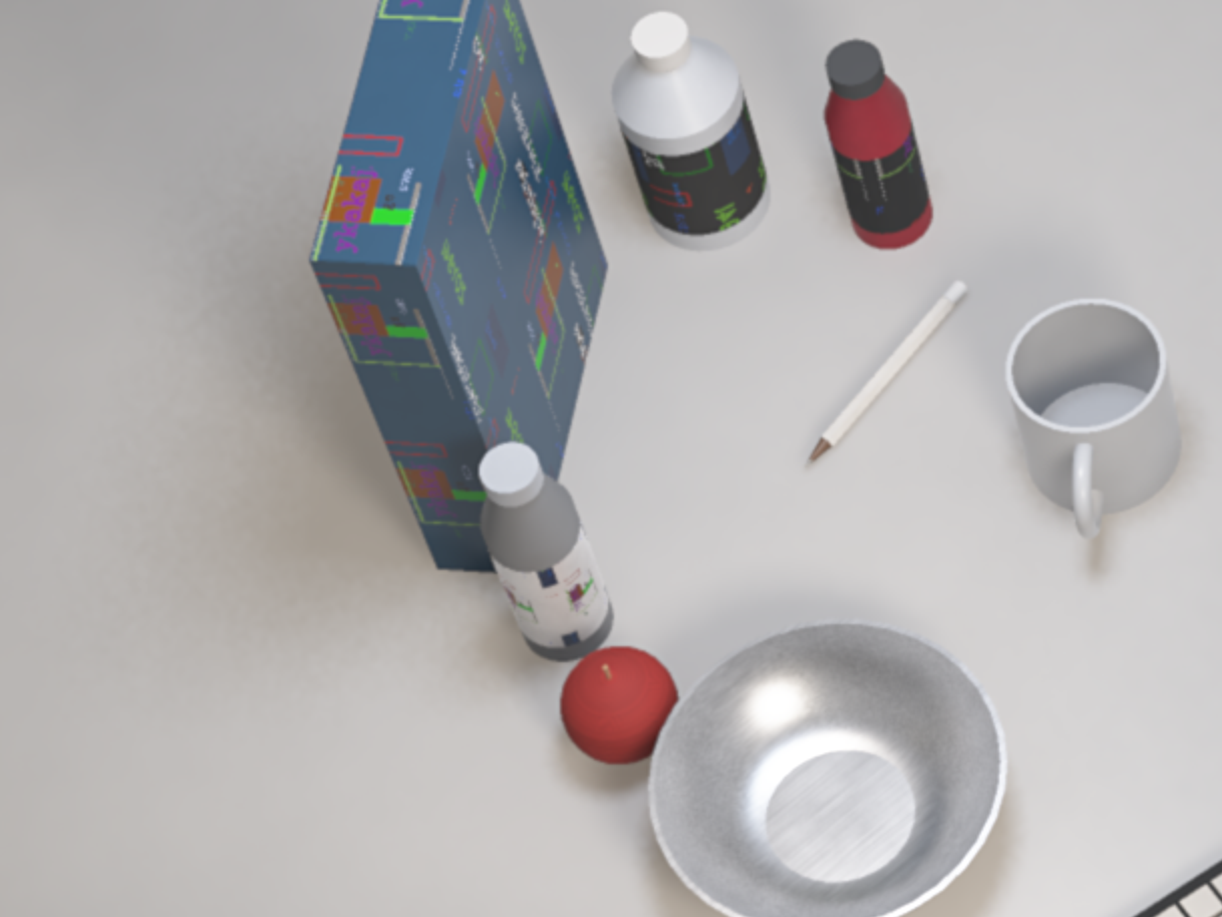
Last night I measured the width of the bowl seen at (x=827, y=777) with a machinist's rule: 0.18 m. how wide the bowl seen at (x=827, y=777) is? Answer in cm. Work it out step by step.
True size: about 18.0 cm, as given
There's nothing to calculate: the width is 18.0 cm.
